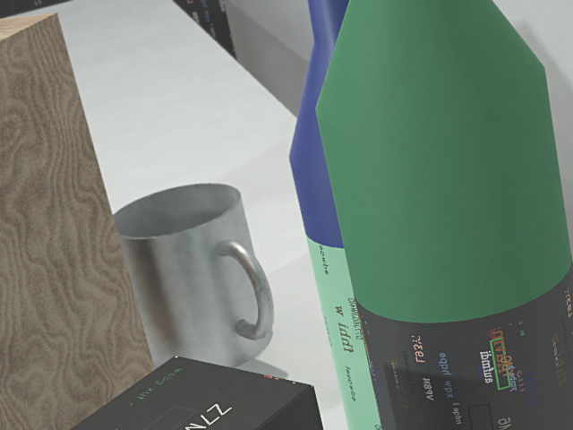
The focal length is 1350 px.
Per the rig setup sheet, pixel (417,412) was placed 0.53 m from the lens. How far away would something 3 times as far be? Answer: 1.59 m
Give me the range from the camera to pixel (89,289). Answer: ~0.76 m
